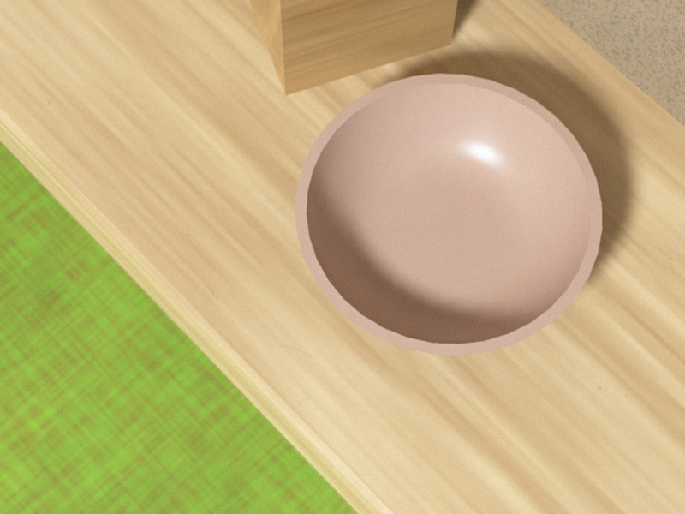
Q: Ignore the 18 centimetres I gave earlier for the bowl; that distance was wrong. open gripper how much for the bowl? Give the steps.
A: Depth ≈ 38.6 cm
Edges: (294, 214), (601, 214)
Size in the image = 601 − 294 = 307 px
Focal length ≈ 1470 px
Actual size = depth × size in the image / focal length = 38.6 × 307 / 1470 = 8.1 cm
